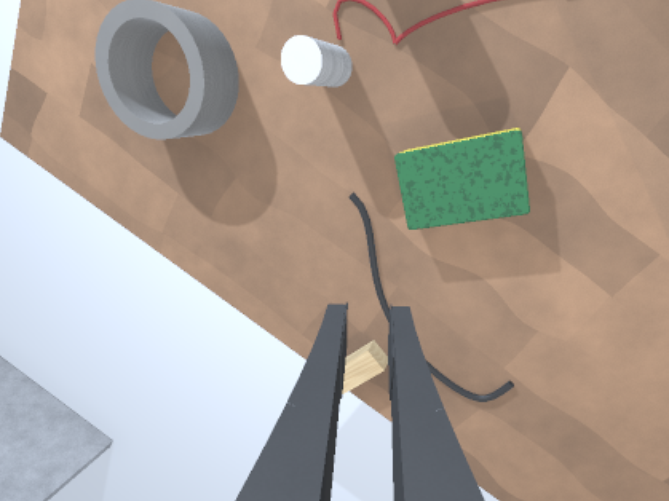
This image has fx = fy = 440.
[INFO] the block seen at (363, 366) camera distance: 41cm
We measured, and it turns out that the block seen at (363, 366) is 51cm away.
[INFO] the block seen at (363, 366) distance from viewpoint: 51cm
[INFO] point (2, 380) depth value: 237cm
